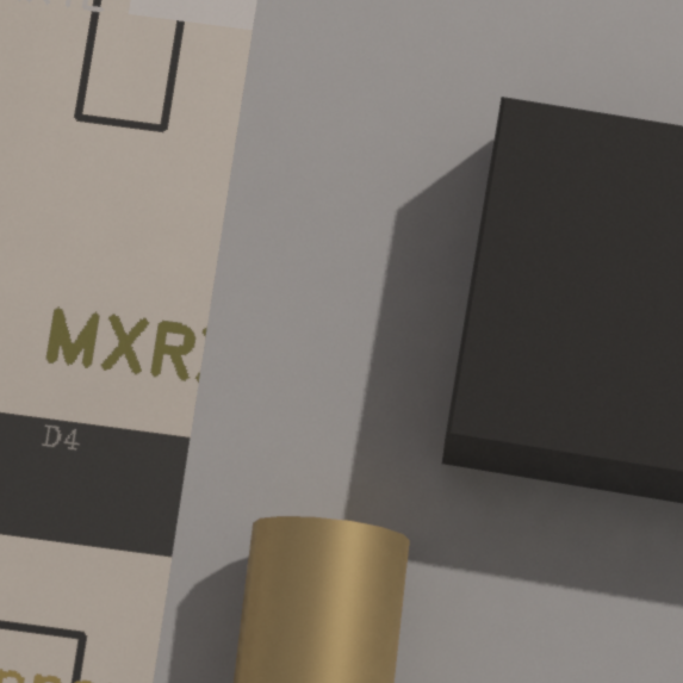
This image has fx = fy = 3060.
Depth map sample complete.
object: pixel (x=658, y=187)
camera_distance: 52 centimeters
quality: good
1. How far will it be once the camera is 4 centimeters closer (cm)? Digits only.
48
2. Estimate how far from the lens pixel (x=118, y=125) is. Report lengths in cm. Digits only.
54.9
